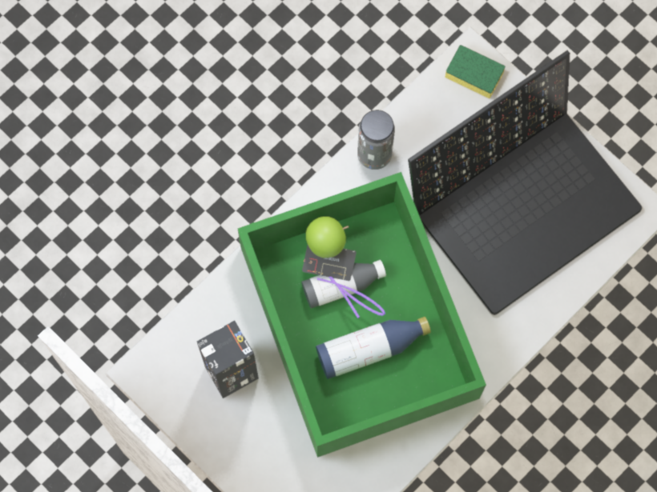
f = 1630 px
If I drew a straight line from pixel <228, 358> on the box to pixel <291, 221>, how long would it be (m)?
Approx. 0.3 m
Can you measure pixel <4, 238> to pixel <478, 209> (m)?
Approx. 1.22 m
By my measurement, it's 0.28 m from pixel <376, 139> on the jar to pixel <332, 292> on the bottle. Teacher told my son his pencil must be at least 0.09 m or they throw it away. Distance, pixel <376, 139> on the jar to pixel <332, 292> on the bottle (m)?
0.28 m
